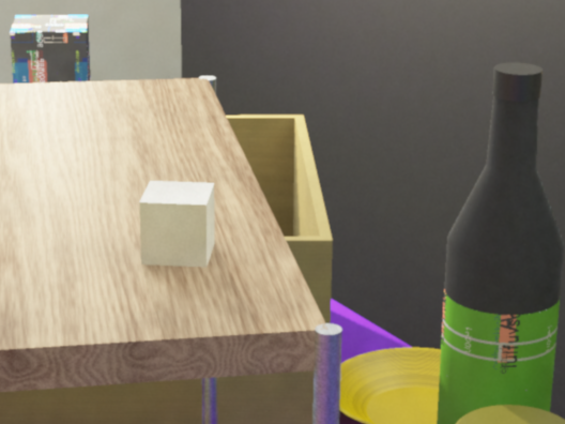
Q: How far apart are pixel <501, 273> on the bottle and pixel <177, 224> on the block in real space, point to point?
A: Somewhere around 357 mm.
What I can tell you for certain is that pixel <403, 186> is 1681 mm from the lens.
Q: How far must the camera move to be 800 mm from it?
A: That would be 881 mm.
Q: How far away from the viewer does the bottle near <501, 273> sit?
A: That's 929 mm.
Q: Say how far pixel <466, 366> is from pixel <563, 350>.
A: I get 562 mm.
